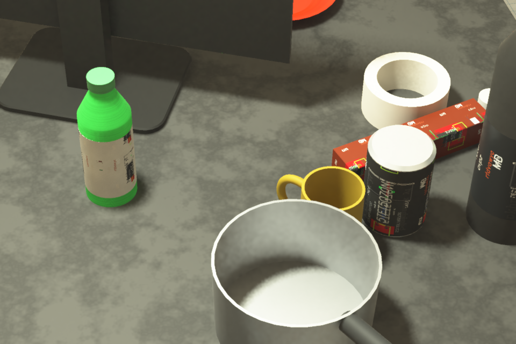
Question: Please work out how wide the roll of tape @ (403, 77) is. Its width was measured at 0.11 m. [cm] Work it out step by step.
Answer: Actual span = 11.0 cm (from the question)
So the width is 11.0 cm.
